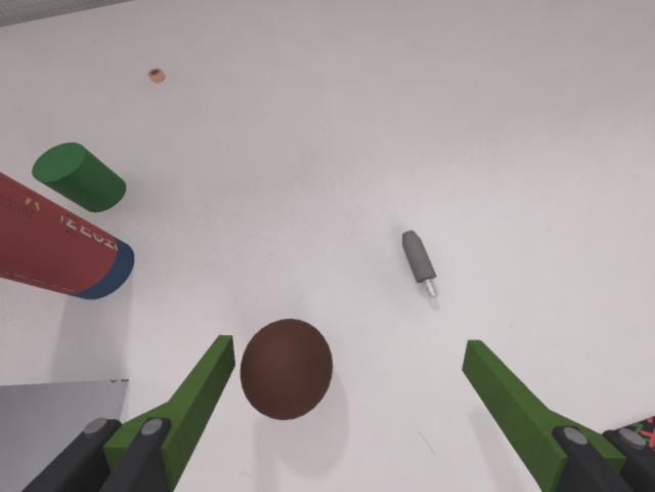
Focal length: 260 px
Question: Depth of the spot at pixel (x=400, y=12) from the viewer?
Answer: 28.9 cm

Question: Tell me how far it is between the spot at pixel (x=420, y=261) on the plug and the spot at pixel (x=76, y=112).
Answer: 34.5 cm

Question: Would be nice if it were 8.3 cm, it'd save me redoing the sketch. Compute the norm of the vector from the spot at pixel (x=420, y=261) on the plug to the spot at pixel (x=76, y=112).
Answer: 34.5 cm

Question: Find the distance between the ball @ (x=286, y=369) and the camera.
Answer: 10.2 cm

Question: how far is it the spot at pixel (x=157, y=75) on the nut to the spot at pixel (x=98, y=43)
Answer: 13.1 cm

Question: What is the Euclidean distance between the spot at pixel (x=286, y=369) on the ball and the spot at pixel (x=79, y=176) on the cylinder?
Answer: 18.8 cm

